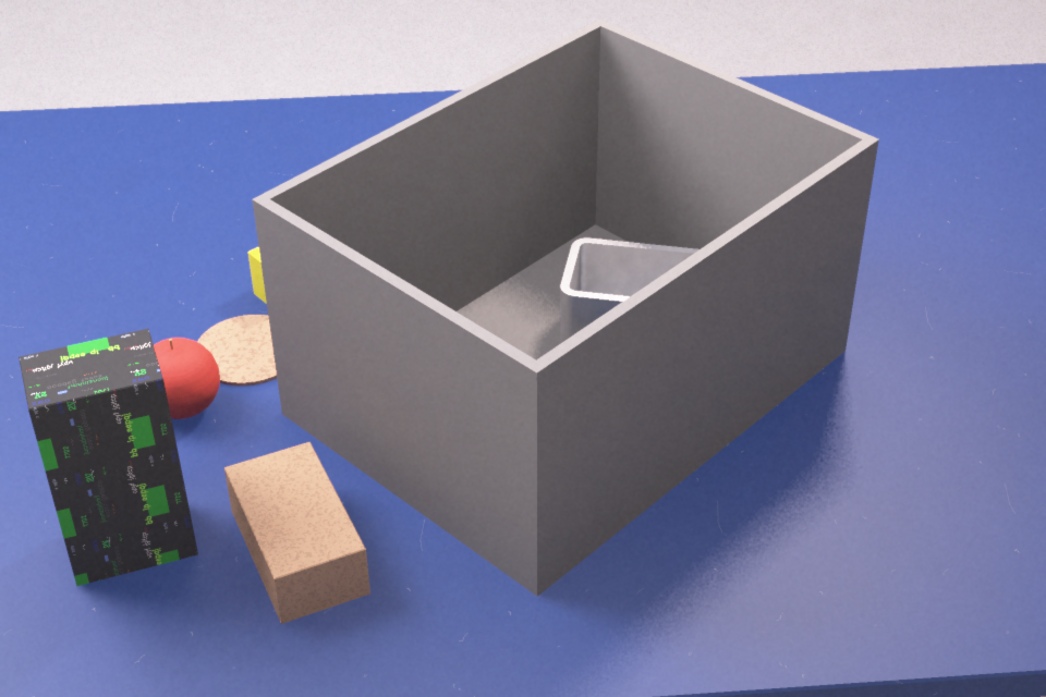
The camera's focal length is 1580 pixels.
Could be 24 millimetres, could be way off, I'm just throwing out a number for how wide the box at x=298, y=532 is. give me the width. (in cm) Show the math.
Depth ≈ 118.6 cm
Endpoints: (249, 552), (345, 509)
Apparent size = √((345 - 249)² + (552 - 509)²) = 105 px
Physical size = depth · apparent size / focal length = 118.6 · 105 / 1580 = 7.9 cm
